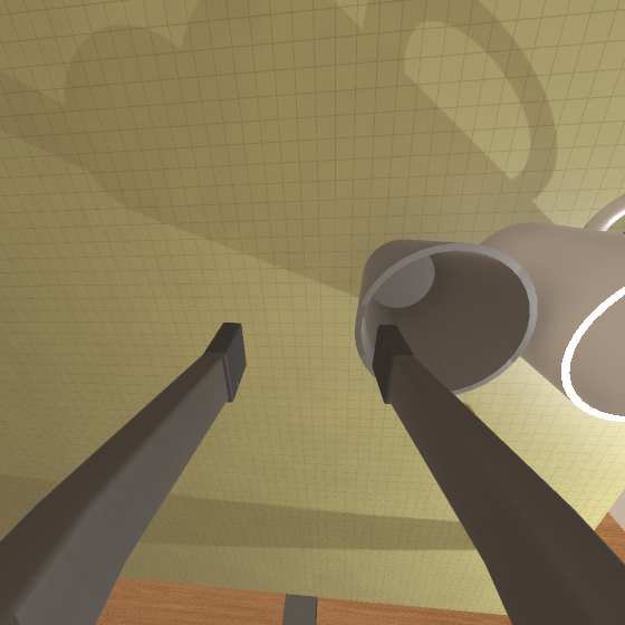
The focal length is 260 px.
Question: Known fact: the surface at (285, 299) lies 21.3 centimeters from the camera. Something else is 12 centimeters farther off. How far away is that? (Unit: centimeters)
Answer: 33.3

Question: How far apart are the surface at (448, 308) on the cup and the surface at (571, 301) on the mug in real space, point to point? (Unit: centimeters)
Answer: 6.6

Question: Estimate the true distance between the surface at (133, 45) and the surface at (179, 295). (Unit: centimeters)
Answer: 15.8

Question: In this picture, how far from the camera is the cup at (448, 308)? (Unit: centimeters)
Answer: 17.1

